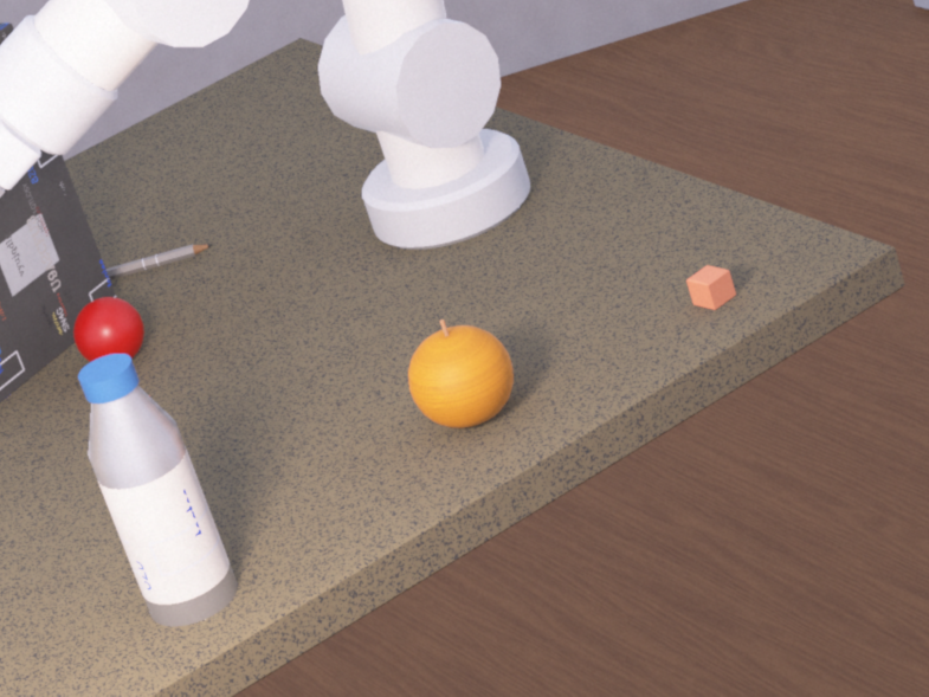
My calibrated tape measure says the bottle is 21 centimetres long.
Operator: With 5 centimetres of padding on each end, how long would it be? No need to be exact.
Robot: 31 centimetres
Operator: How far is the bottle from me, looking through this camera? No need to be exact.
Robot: Around 231 centimetres
